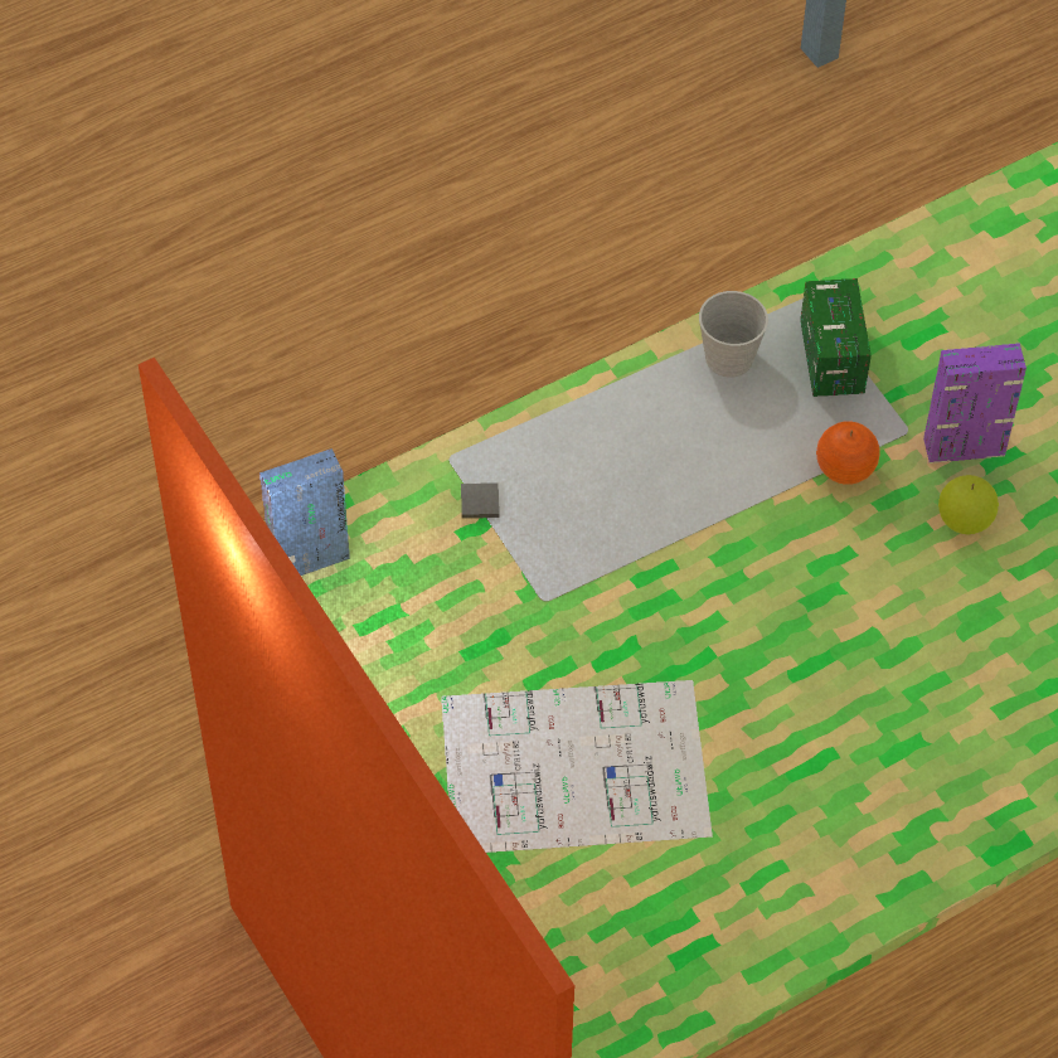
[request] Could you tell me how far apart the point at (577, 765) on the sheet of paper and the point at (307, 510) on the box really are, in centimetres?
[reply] about 43 centimeters
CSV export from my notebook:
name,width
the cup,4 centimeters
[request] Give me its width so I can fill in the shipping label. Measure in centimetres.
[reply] 4 centimeters
